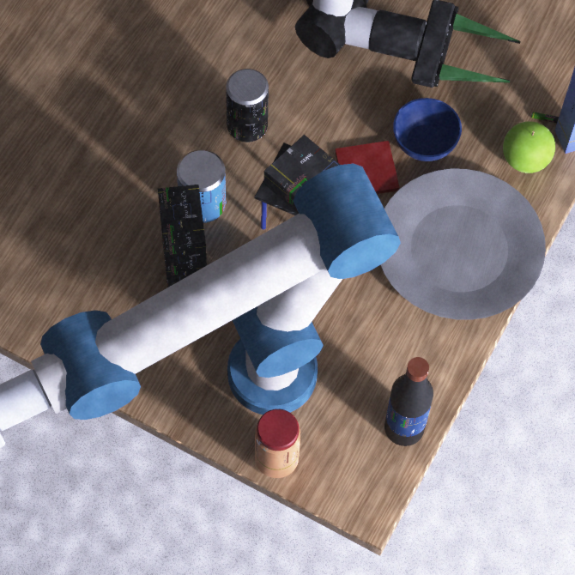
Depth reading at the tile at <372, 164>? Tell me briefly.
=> About 2.82m from the camera.
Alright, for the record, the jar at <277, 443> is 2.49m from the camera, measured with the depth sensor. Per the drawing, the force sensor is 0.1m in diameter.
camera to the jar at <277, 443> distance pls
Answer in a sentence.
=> It's 2.49m.
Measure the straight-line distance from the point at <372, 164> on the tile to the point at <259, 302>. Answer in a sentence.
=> It comes to 0.57m.
